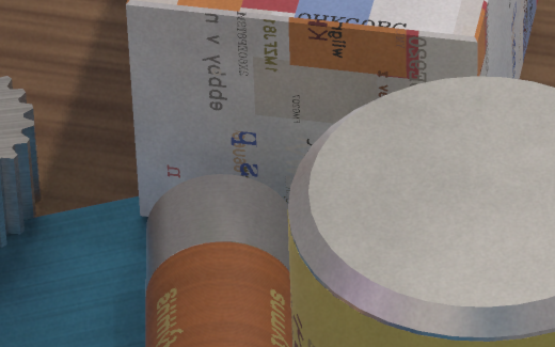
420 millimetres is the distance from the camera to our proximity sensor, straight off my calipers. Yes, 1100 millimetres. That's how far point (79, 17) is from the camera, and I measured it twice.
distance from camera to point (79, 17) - 1100 millimetres
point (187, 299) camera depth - 974 millimetres
